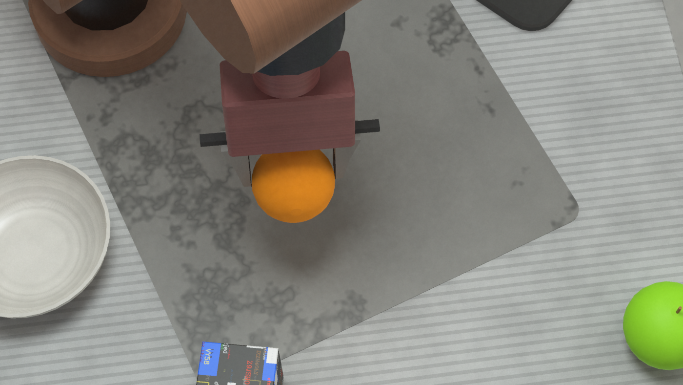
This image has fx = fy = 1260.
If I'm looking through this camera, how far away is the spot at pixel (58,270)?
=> 107.5 centimetres
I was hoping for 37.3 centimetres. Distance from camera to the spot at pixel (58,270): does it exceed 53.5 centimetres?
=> Yep
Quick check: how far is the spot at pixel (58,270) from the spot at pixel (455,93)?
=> 38.6 centimetres
